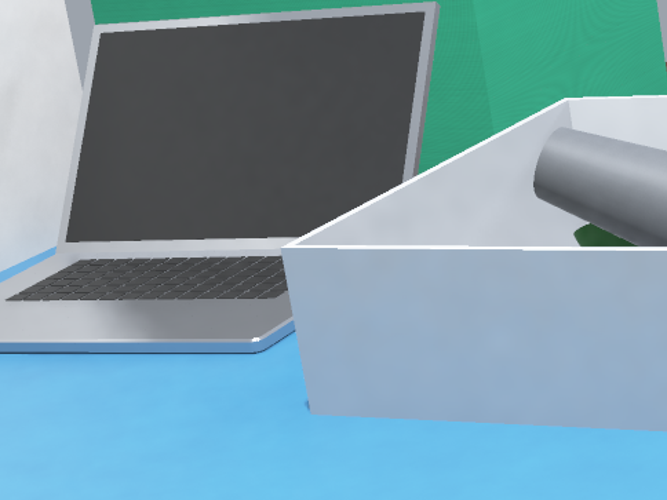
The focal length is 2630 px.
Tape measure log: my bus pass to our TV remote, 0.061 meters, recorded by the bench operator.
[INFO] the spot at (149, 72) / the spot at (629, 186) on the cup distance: 0.72 meters
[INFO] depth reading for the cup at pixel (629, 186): 1.72 meters
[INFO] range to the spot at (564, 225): 2.08 meters
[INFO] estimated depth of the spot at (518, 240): 2.02 meters
